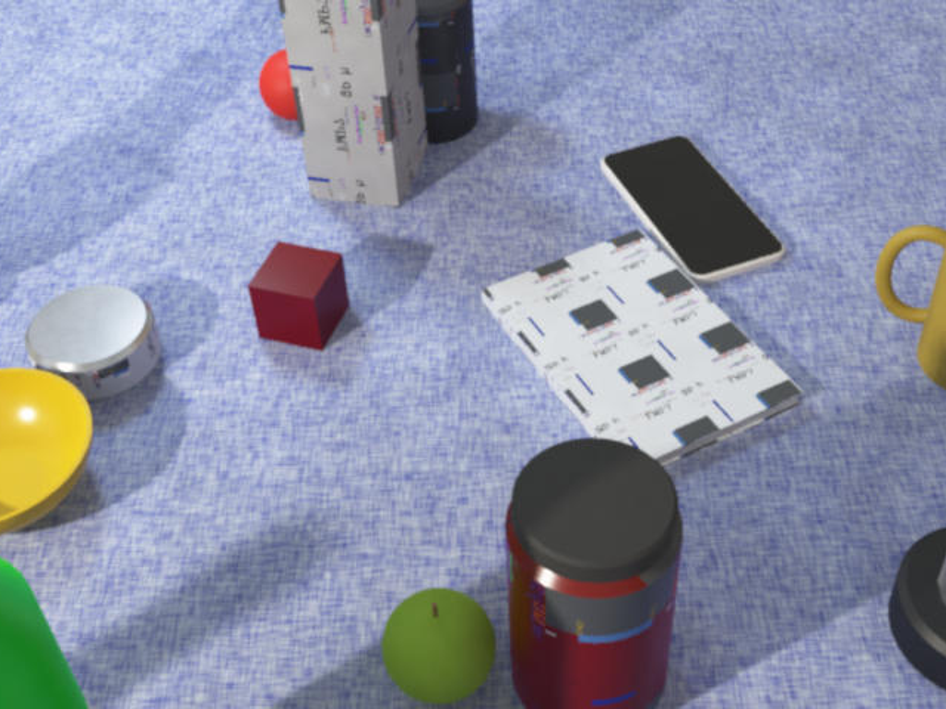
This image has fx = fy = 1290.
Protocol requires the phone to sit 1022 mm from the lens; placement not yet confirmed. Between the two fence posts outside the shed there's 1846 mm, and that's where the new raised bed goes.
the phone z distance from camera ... 947 mm
